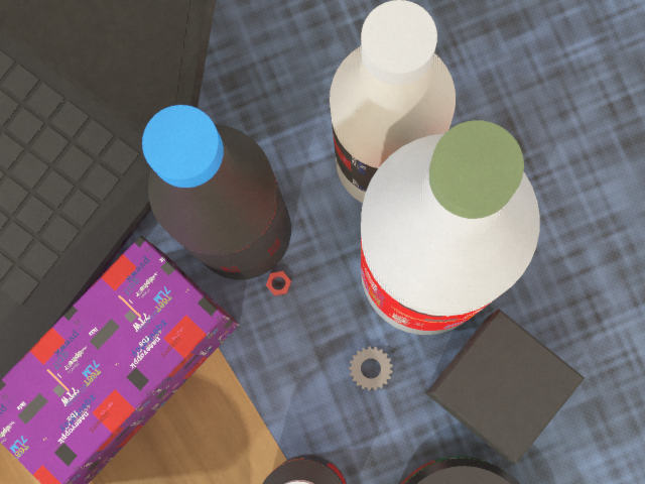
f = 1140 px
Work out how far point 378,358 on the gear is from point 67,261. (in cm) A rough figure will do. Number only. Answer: 19
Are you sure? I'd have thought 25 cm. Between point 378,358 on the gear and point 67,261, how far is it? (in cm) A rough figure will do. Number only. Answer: 19
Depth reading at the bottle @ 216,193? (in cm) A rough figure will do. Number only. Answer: 49
